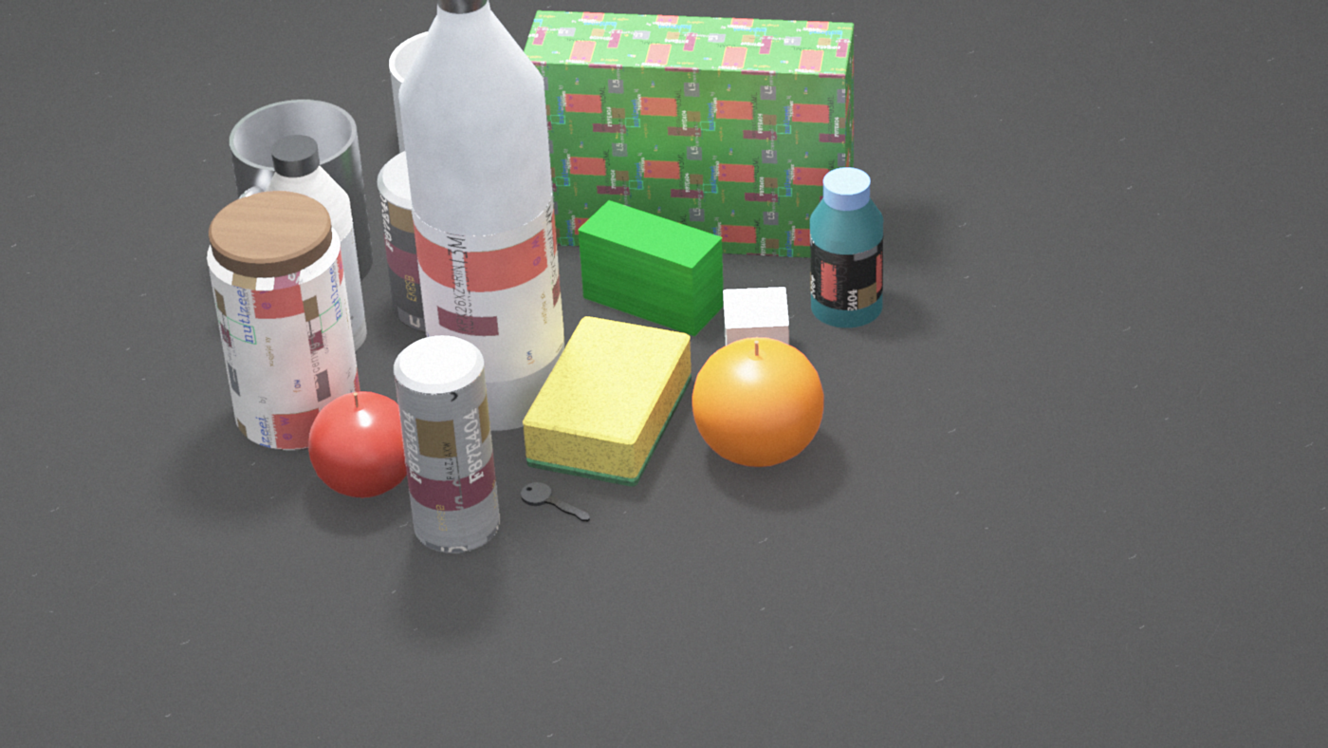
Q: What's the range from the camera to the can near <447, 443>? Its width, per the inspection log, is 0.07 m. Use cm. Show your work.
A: Physical span = 7.0 cm, as given
Edges: (404, 450), (490, 439)
Apparent span = √((490 - 404)² + (450 - 439)²) = 87 px
Focal length ≈ 2860 px
Distance = focal length · physical span / apparent span = 2860 · 7.0 / 87 = 230.1 cm
